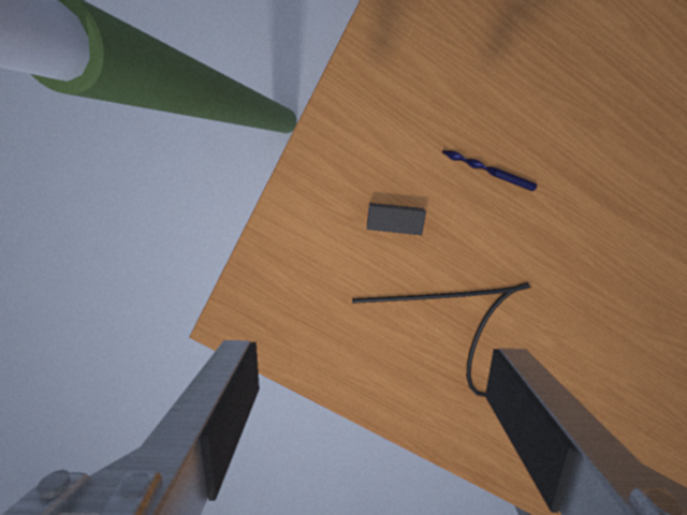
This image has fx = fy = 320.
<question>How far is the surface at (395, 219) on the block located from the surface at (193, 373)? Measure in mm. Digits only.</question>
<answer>1656</answer>
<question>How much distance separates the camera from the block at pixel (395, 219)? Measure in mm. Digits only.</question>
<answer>339</answer>
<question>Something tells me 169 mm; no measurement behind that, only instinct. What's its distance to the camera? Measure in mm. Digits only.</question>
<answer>339</answer>
